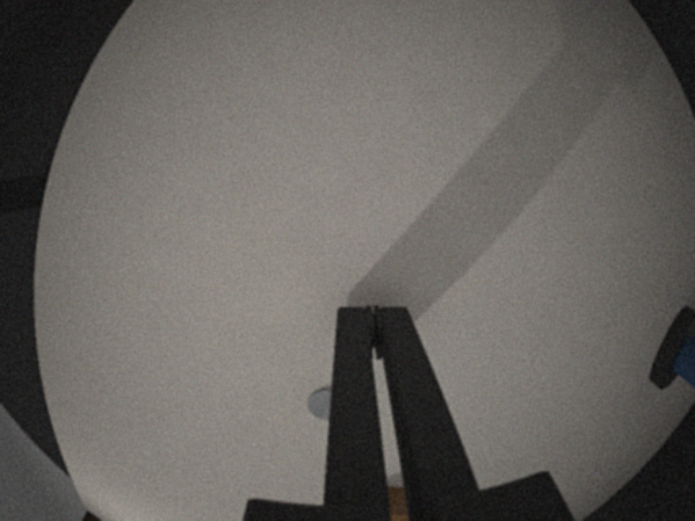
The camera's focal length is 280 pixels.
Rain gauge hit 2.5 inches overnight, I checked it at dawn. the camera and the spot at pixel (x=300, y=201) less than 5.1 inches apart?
Yes
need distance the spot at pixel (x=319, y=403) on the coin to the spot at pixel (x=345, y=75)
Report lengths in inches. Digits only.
5.7
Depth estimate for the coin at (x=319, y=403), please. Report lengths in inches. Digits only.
4.9
